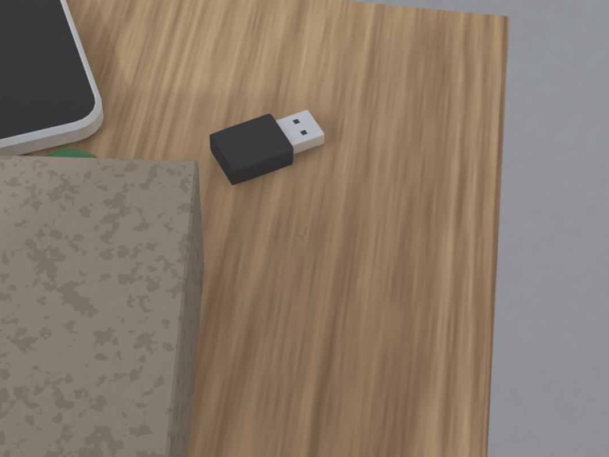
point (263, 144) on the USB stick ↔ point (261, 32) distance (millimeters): 60
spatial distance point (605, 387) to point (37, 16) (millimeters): 948
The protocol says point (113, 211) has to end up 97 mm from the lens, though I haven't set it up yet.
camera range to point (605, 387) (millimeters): 1305
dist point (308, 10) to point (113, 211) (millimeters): 149
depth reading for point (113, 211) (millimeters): 357
